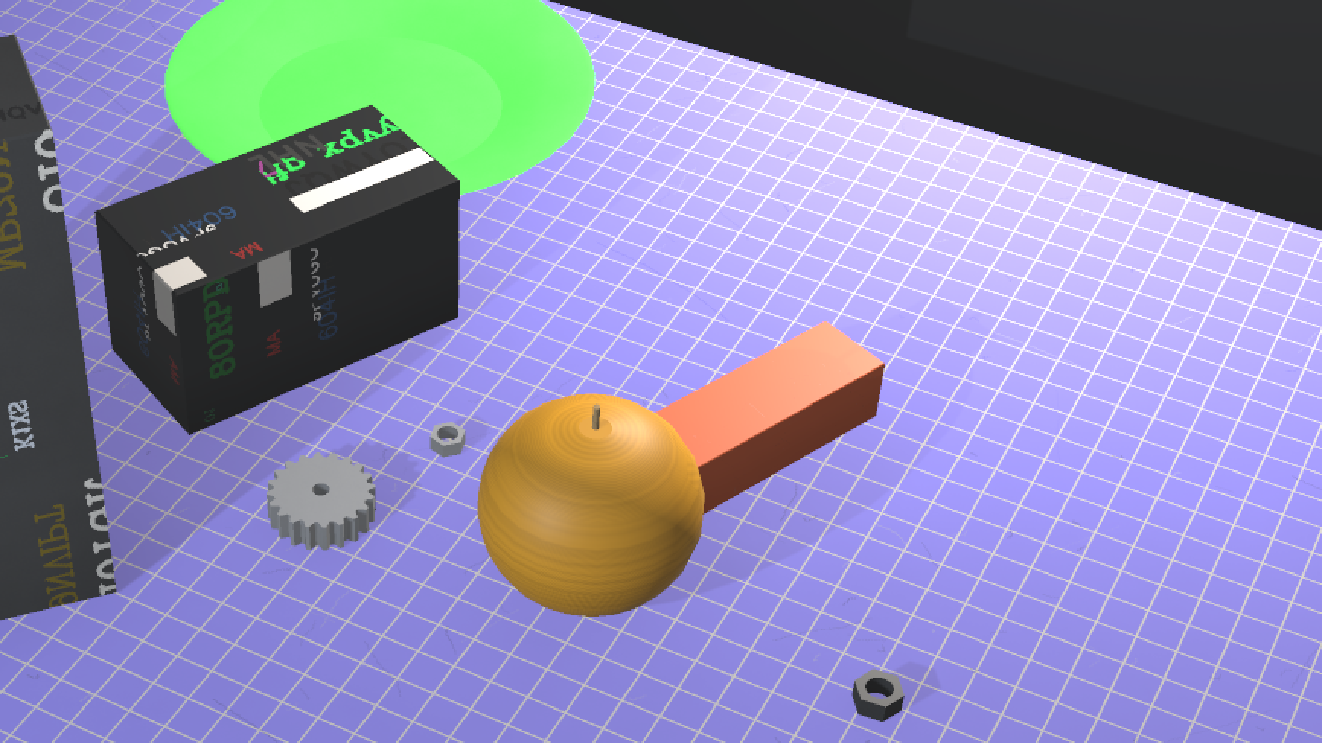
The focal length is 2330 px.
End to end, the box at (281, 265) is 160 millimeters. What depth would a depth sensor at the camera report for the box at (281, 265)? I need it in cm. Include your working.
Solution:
True span ~ 16.0 cm (from the question)
Edges: (110, 335), (459, 200)
Span in pixels = sqrt((459 - 110)**2 + (335 - 200)**2) = 374 px
Distance from the camera = focal length * true span / span in pixels = 2330 * 16.0 / 374 = 99.7 cm
